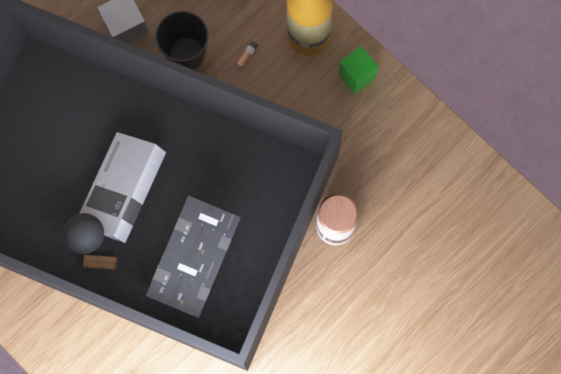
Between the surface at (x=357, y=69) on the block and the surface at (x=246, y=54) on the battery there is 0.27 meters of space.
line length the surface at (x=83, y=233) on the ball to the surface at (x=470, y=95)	1.71 meters
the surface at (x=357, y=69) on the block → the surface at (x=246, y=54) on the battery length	0.27 meters
